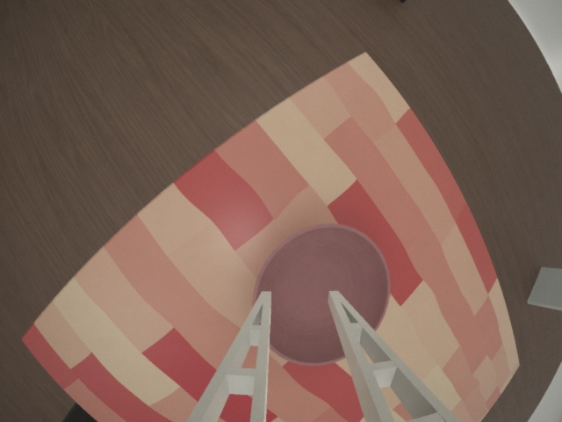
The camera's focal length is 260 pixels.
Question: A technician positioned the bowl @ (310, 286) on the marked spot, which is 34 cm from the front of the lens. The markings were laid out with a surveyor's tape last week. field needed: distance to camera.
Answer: 34 cm

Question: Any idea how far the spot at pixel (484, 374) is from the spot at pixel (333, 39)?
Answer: 174 cm

